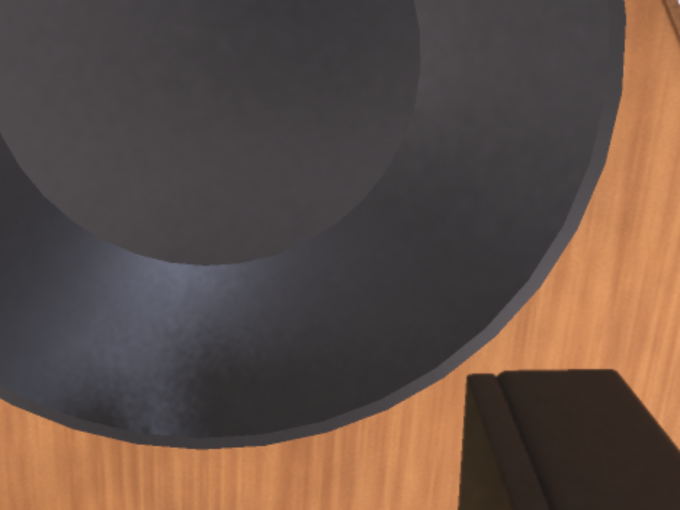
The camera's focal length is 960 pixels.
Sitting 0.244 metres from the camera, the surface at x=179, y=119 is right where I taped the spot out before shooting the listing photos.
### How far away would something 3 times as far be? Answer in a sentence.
That comes to 0.732 metres.

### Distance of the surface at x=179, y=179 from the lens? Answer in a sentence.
The camera is 0.25 metres from the surface at x=179, y=179.

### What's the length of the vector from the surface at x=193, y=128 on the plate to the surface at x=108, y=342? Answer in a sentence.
It comes to 0.062 metres.

